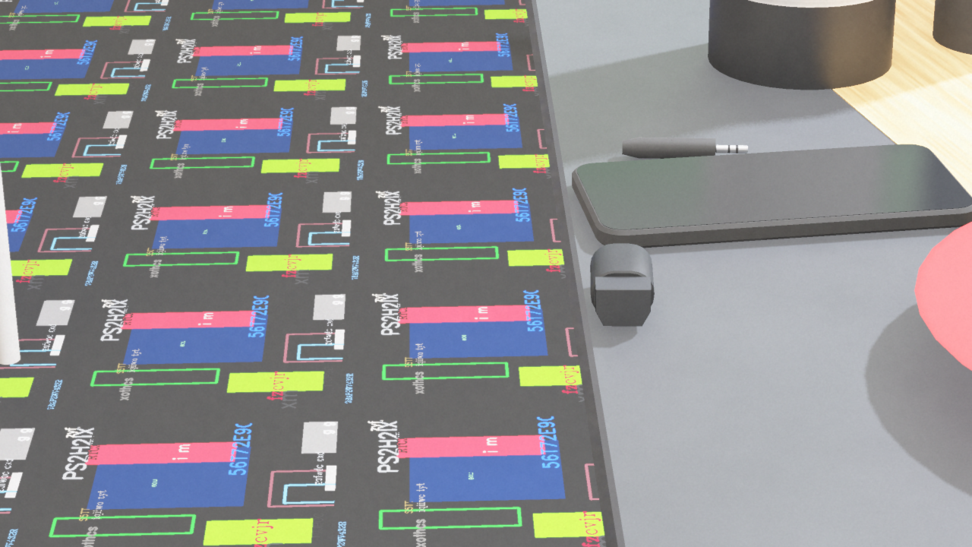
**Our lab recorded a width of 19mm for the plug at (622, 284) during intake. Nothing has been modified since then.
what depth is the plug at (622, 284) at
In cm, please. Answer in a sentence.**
It's 70.7 cm away.

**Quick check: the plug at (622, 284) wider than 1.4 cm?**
Yes

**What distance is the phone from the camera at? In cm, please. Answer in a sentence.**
The depth is 78.8 cm.

